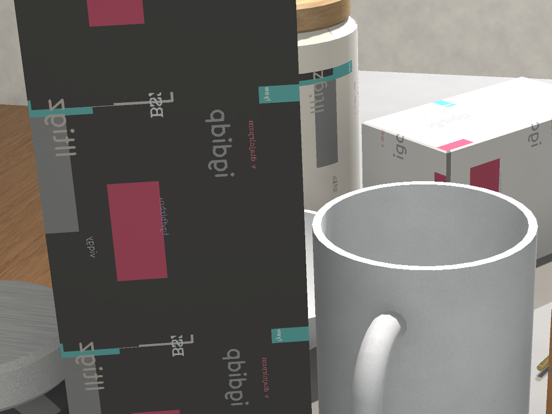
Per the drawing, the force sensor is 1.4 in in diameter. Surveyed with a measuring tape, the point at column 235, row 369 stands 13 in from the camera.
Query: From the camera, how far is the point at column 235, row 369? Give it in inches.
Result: 13 in
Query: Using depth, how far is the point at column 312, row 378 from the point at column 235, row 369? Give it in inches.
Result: 13 in
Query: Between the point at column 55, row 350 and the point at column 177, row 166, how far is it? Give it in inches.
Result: 5.8 in
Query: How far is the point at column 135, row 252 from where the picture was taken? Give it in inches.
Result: 12.4 in
